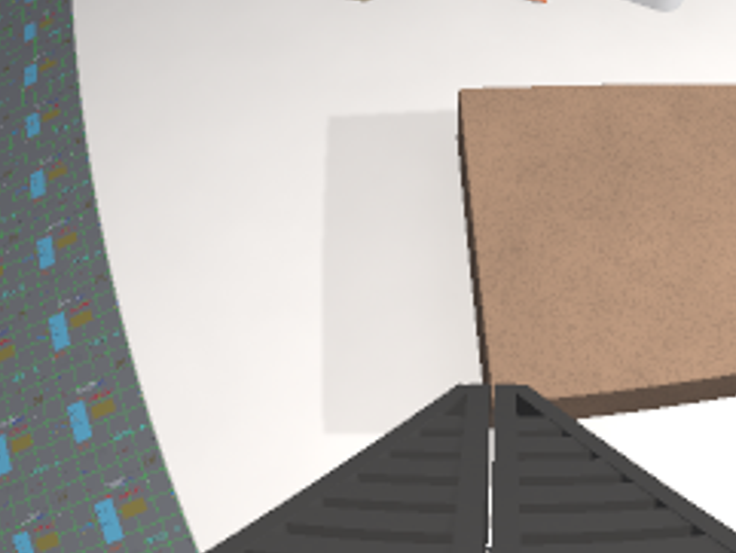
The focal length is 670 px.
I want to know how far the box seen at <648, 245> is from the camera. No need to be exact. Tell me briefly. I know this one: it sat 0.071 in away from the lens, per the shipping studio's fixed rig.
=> Roughly 15 in. The 0.071 in figure must have the wrong number or unit.
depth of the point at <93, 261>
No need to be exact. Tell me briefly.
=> Roughly 51 in from the viewpoint.
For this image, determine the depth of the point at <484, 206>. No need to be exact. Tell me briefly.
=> That's 16 in.
